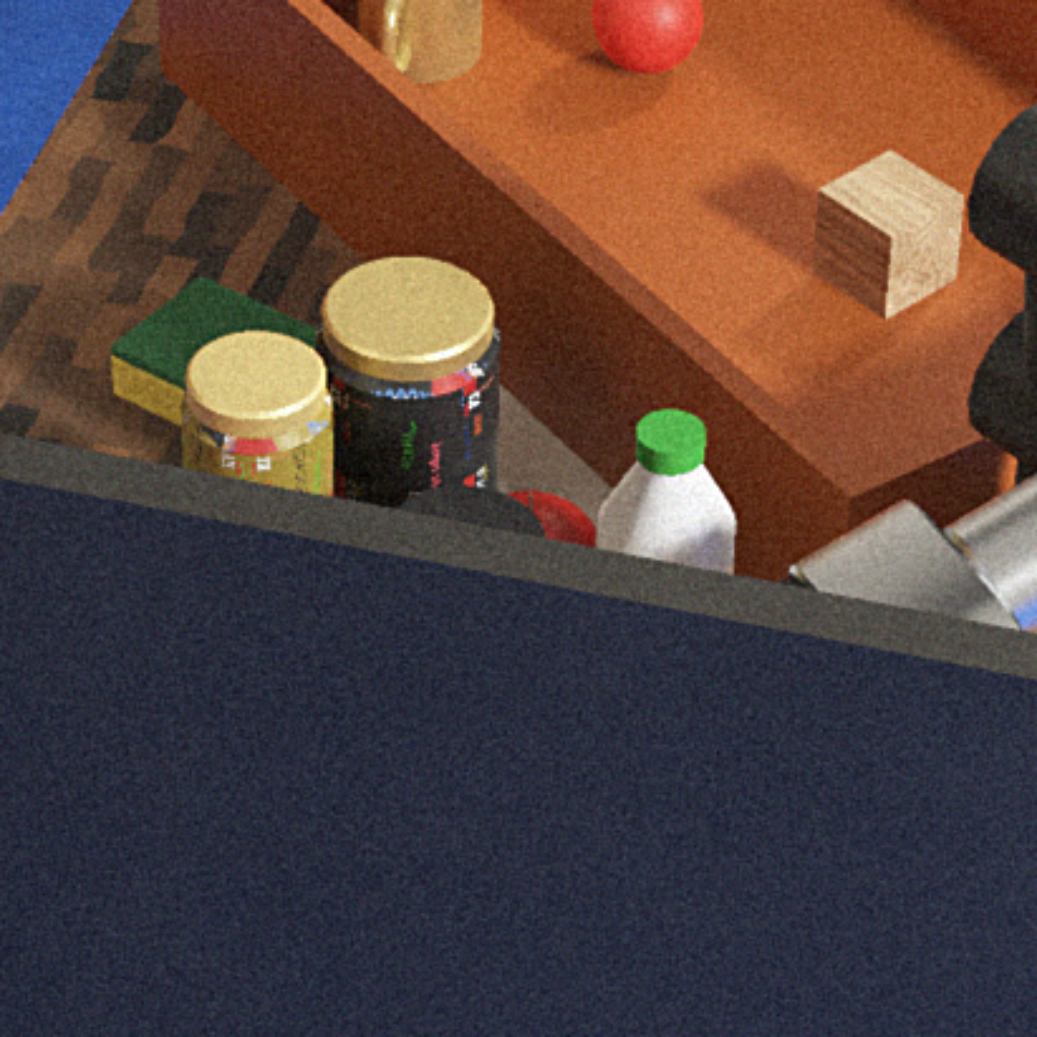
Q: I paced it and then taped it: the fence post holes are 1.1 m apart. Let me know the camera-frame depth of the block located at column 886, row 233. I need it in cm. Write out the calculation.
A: Real size: about 8.6 cm
Edge pixels: (819, 189), (954, 277)
Size in pixels = sqrt((954 - 819)^2 + (277 - 189)^2) = 161 px
Focal length: about 4500 px
Distance from the camera = focal length * real size / size in pixels = 4500 * 8.6 / 161 = 240.4 cm
